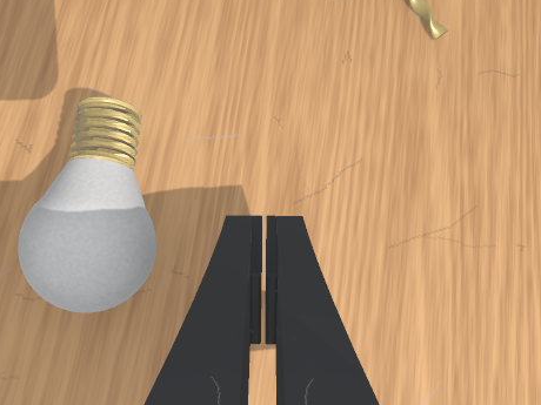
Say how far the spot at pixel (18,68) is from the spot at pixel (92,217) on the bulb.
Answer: 5.4 centimetres
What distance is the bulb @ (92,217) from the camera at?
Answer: 10.1 centimetres
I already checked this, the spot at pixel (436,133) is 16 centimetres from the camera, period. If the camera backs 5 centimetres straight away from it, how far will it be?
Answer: 21 centimetres
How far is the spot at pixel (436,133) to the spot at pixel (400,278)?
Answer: 4.5 centimetres
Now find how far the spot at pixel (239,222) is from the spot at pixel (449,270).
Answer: 6.9 centimetres
